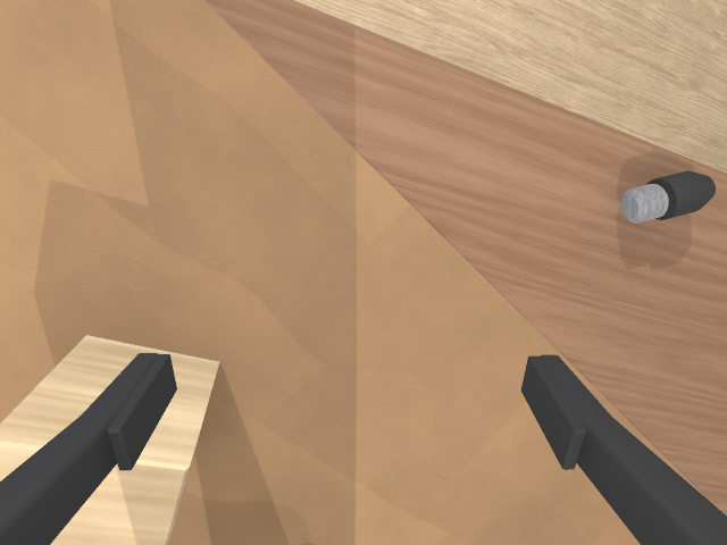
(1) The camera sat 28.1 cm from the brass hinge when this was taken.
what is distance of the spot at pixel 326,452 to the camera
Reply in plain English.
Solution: Roughly 20.5 cm from the viewpoint.
